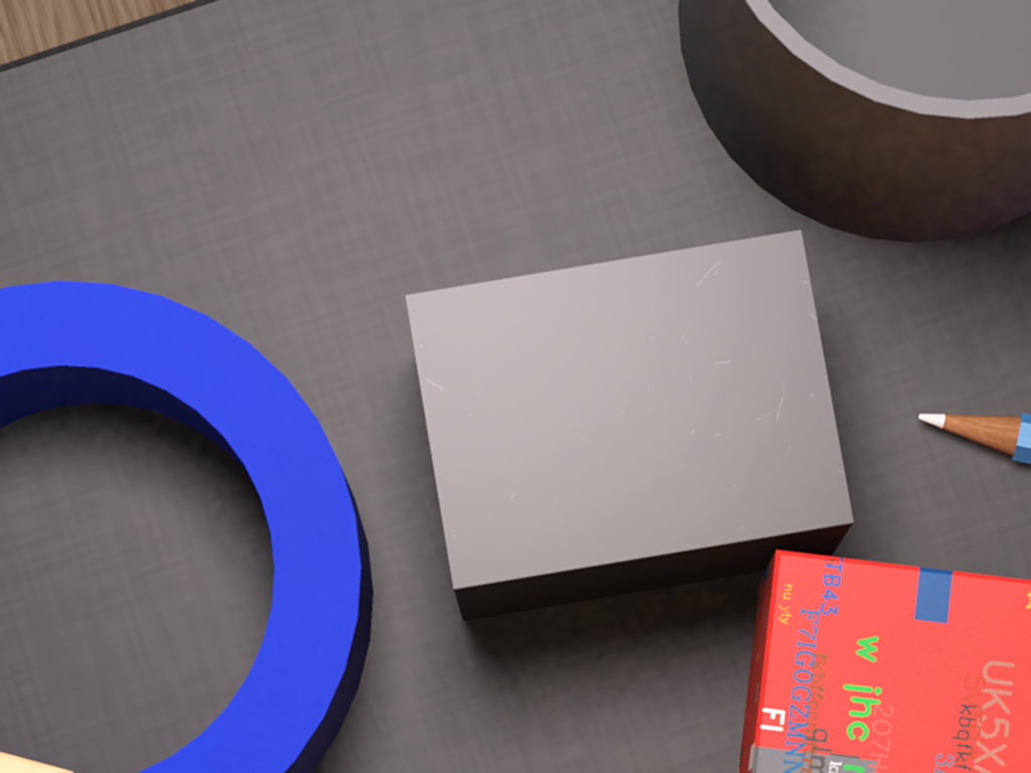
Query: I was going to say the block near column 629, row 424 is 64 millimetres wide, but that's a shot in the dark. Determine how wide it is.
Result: ~71 millimetres.
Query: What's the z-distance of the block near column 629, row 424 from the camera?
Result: ~692 millimetres.
